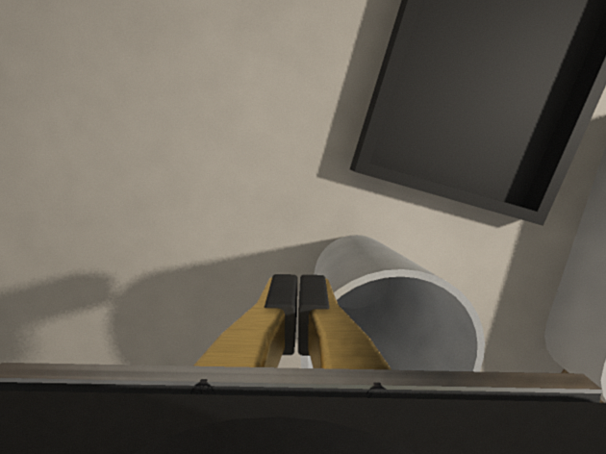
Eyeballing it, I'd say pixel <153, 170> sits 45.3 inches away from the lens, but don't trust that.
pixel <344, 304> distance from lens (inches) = 9.6
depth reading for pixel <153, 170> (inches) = 8.8
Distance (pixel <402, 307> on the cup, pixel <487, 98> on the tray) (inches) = 5.4
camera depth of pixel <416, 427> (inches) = 2.3
